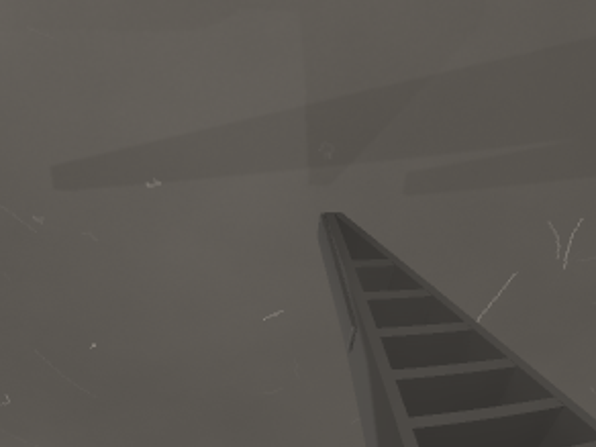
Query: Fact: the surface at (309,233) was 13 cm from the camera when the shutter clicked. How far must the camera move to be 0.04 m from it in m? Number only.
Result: 0.09
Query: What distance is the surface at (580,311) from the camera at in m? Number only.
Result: 0.158
